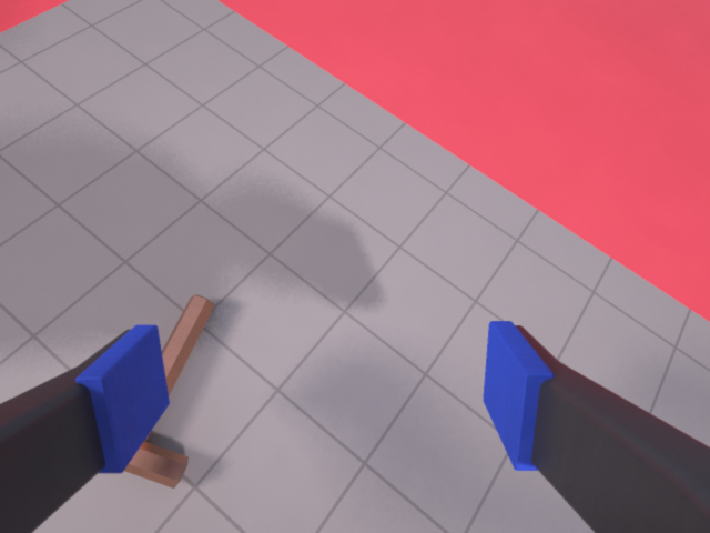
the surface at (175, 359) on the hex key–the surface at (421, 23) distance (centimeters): 23
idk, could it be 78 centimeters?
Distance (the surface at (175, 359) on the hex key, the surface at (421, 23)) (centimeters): 23
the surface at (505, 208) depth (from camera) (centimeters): 21
